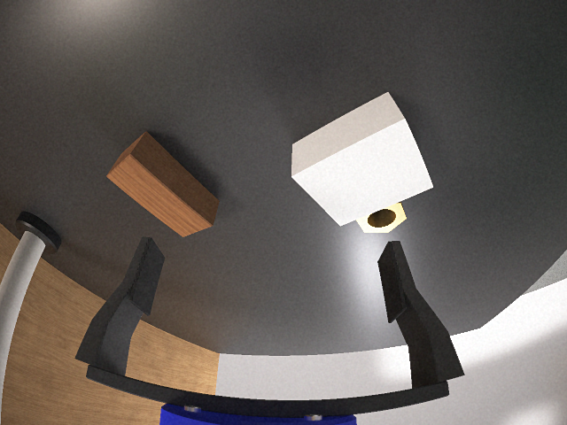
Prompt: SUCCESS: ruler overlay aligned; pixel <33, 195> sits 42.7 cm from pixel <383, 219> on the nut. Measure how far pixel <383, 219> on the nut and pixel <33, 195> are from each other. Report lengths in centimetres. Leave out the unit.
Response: 42.7

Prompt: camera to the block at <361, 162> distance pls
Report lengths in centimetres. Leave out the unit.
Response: 14.9

